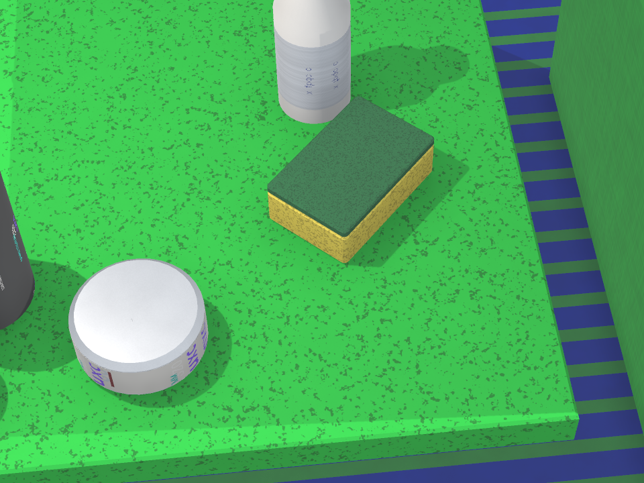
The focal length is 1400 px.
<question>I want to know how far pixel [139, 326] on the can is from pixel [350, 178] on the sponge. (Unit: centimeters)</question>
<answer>17.4 cm</answer>
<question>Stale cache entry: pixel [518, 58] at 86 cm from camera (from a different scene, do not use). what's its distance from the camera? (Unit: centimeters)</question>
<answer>200.6 cm</answer>
